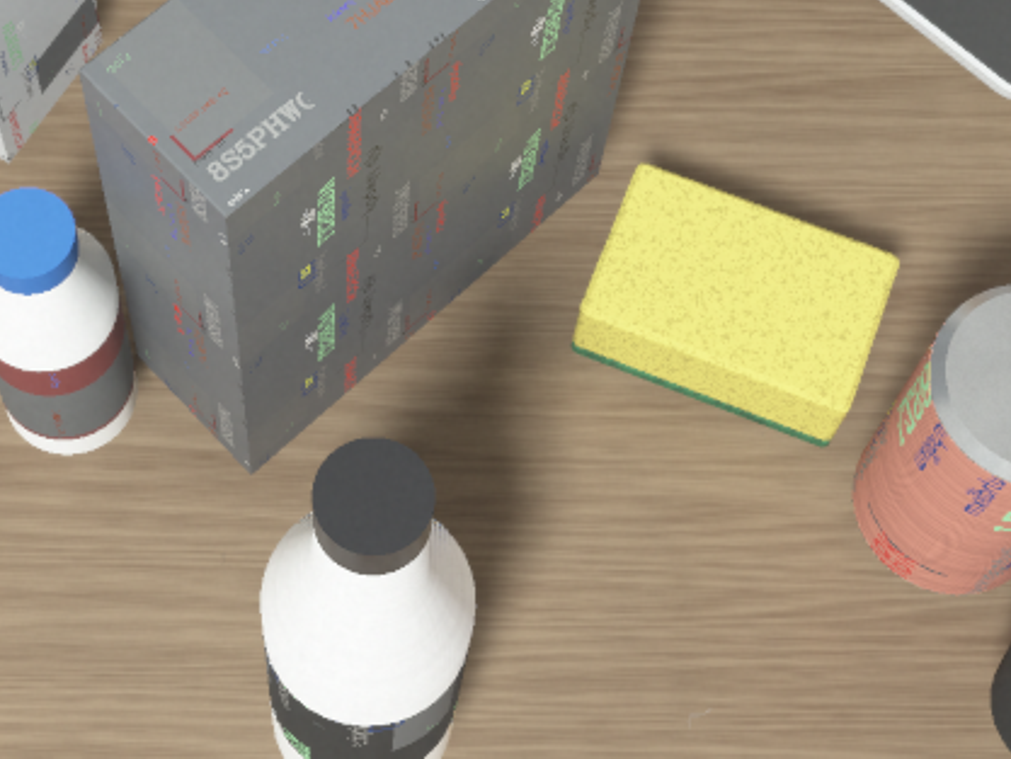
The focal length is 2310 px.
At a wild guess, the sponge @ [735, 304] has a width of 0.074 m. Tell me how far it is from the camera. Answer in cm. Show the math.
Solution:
Physical span ≈ 9.5 cm
Edge pixels: (602, 255), (866, 354)
Span in pixels = √((866 − 602)² + (354 − 255)²) = 282 px
Distance = focal length × physical span / span in pixels = 2310 × 9.5 / 282 = 77.8 cm
